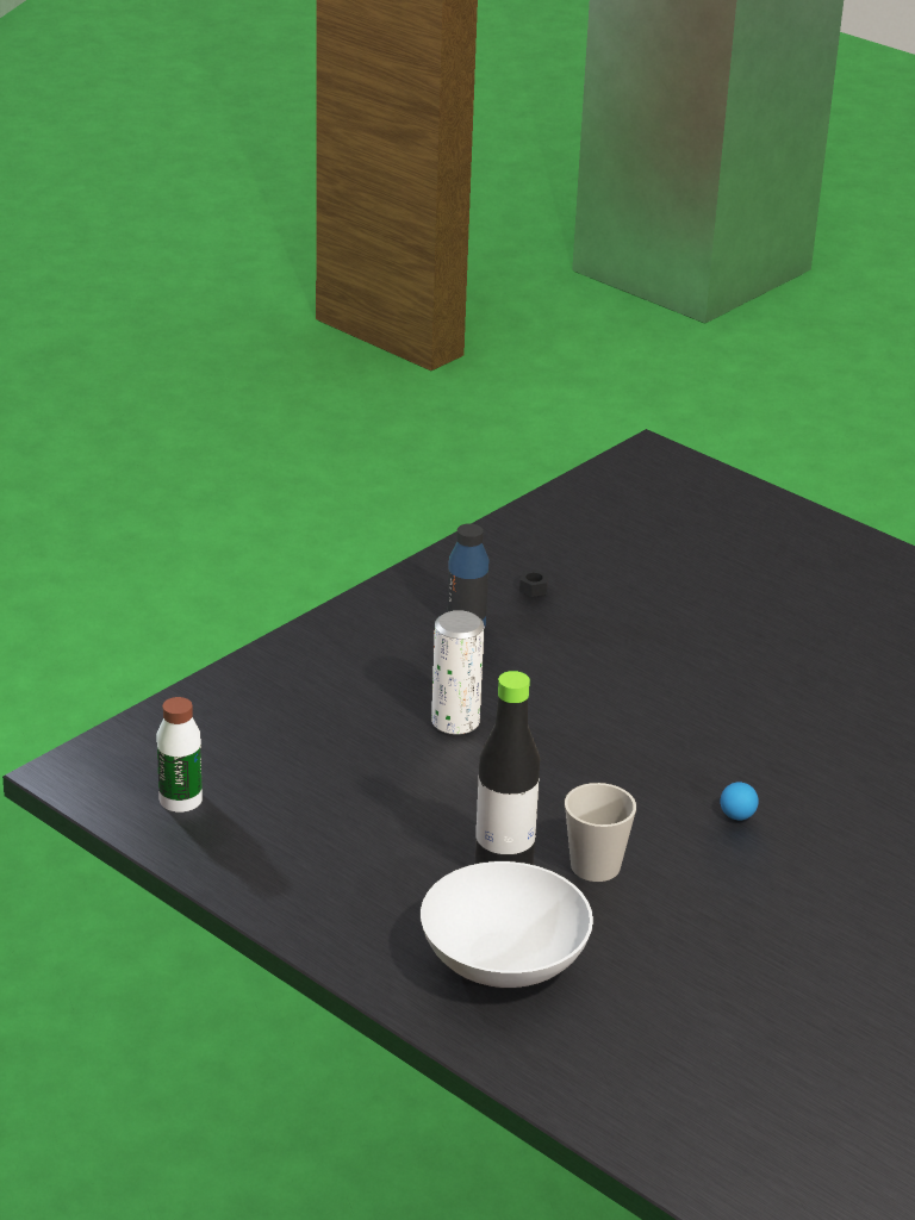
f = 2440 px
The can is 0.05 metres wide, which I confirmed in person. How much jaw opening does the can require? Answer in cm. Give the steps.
Actual span = 5.0 cm (from the question)
There's nothing to calculate: the width is 5.0 cm.
